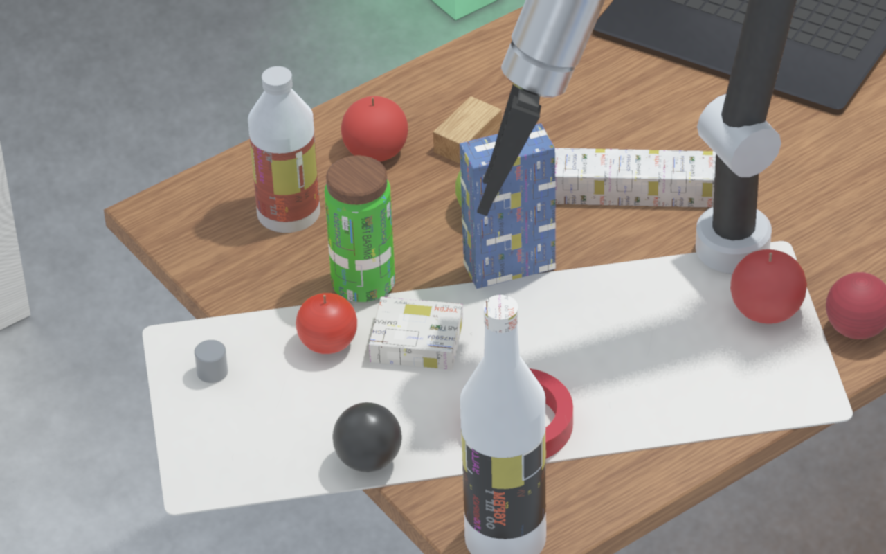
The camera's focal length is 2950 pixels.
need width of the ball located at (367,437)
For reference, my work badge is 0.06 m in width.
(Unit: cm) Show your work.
Distance ≈ 279.4 cm
Endpoints: (332, 437), (401, 437)
Apparent size = 401 − 332 = 69 px
True size = distance × apparent size ÷ focal length = 279.4 × 69 ÷ 2950 = 6.5 cm
